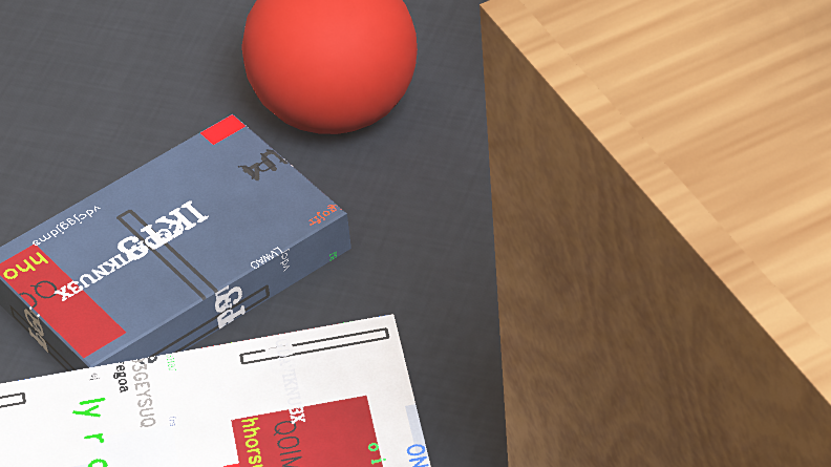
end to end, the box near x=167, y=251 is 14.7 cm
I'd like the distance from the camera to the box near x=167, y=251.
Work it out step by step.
Physical size = 14.7 cm, as given
Opposite edges: (29, 334), (304, 177)
Size in pixels = √((304 − 29)² + (334 − 177)²) = 317 px
Focal length ≈ 2780 px
Depth = focal length × physical size ÷ size in pixels = 2780 × 14.7 ÷ 317 = 128.9 cm
